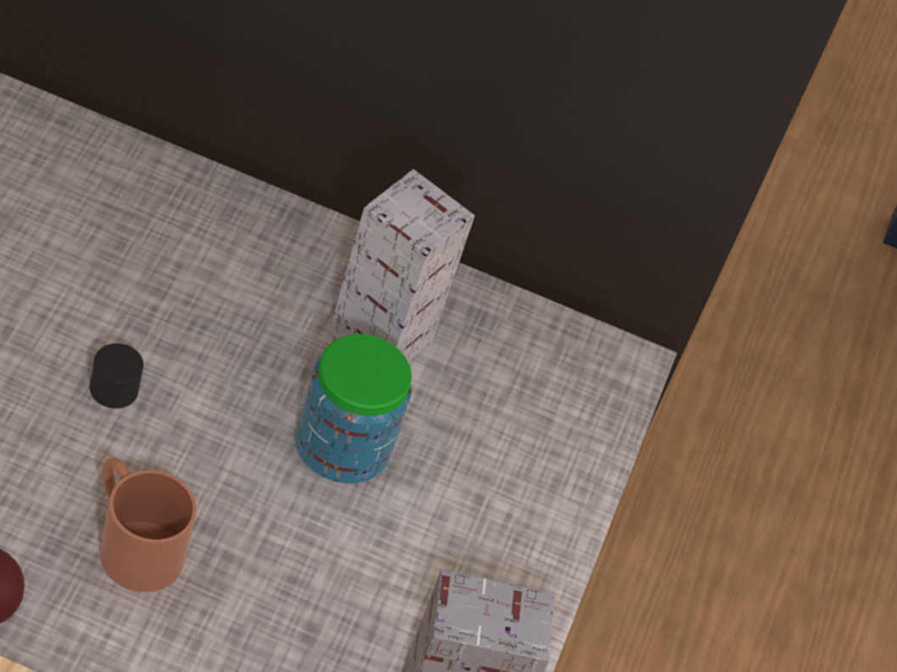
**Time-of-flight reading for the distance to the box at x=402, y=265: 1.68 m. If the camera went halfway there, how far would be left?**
That comes to 0.84 m.

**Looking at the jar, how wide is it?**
0.07 m

